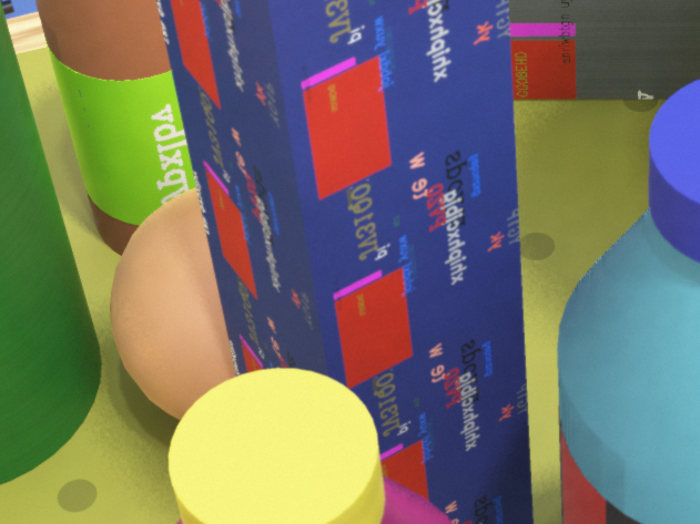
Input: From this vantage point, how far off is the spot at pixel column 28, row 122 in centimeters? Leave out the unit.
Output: 44.4
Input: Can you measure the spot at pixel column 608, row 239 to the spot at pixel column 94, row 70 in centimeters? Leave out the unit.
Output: 13.3
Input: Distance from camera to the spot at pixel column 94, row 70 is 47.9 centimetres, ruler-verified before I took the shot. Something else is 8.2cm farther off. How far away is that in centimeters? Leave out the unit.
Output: 56.1
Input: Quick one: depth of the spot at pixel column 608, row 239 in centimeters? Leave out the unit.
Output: 52
